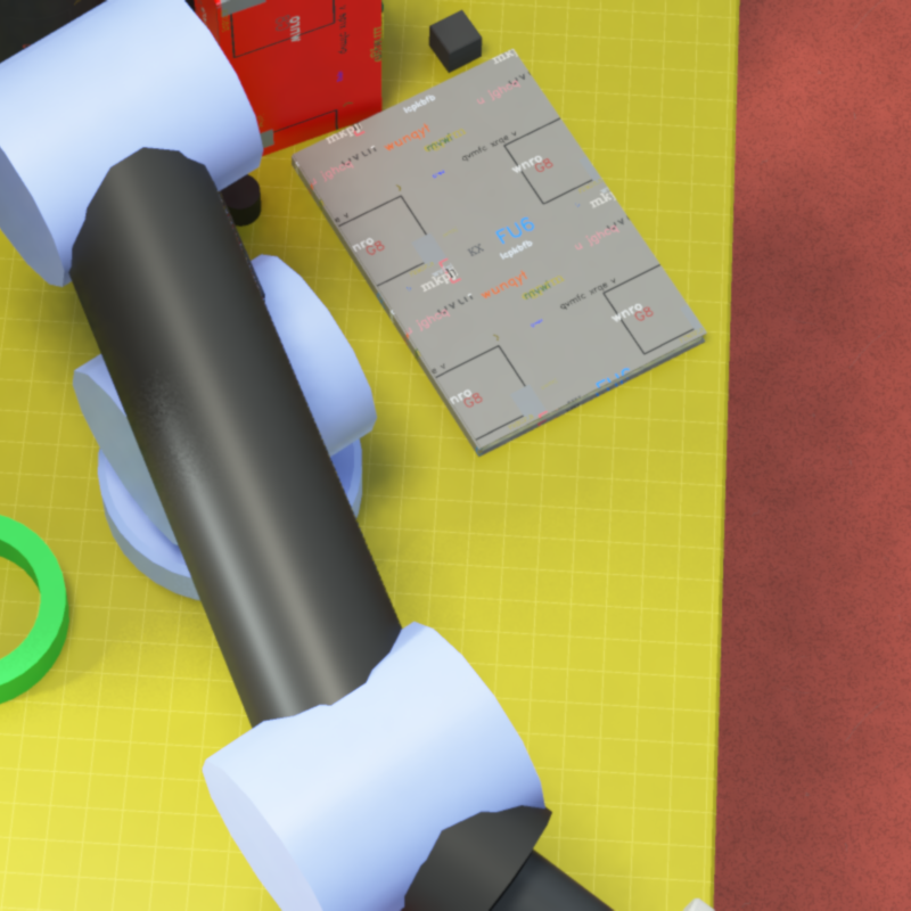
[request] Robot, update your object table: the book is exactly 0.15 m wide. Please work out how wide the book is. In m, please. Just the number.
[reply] 0.15
